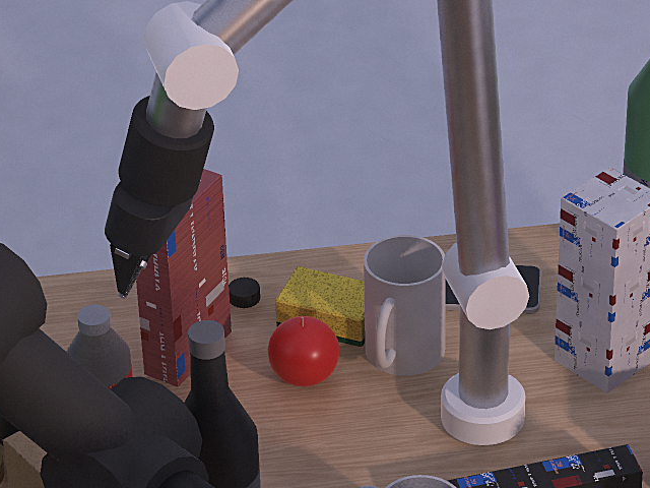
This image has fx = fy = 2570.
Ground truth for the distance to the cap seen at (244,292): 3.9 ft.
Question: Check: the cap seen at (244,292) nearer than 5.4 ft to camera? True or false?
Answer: true

